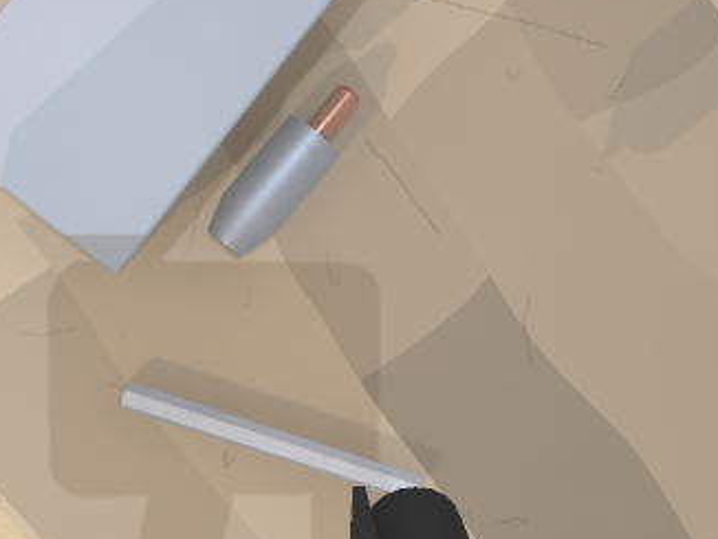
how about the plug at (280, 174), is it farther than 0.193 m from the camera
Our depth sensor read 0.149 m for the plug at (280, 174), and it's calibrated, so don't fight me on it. nope
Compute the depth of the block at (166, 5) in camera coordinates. 0.122 m
